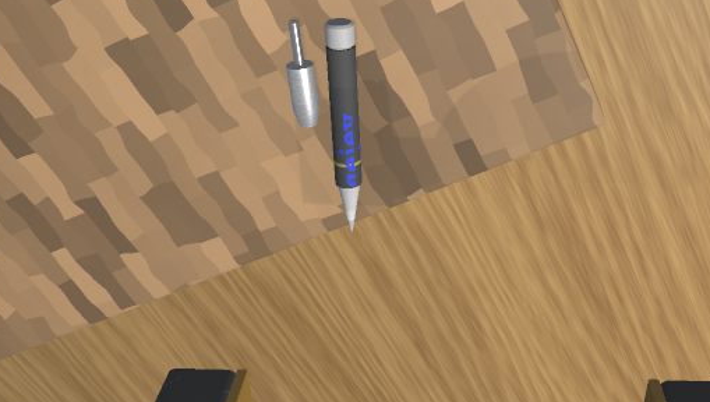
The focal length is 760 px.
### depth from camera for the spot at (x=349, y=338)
I'd say 1.212 meters.

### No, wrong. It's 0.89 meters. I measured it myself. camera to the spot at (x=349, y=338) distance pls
It's 0.89 meters, as stated.

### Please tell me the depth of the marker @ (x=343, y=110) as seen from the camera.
0.223 meters.

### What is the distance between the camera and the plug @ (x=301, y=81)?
0.221 meters from the camera.

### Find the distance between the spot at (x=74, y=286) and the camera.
The camera is 0.284 meters from the spot at (x=74, y=286).

